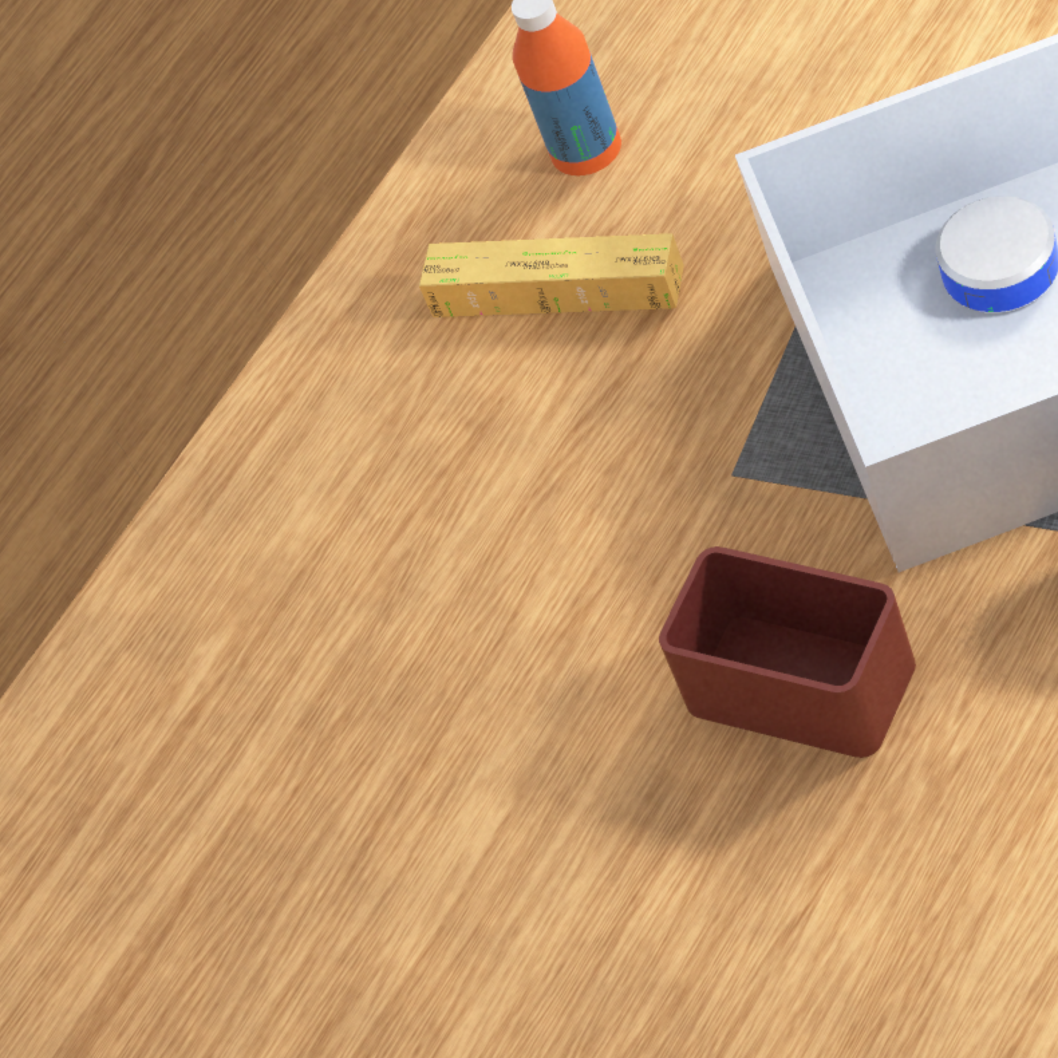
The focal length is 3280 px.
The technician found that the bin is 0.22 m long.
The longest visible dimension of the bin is 0.22 m.
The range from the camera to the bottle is 3.24 m.
